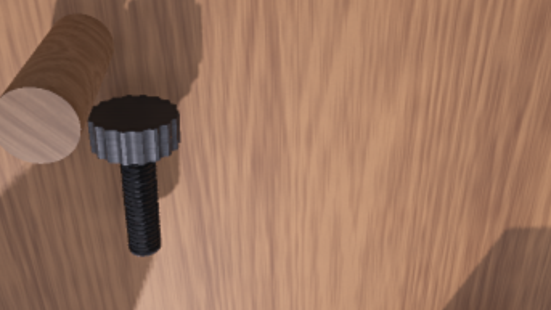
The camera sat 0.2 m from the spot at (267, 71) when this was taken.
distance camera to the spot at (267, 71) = 0.2 m
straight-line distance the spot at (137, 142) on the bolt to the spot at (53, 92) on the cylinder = 0.04 m
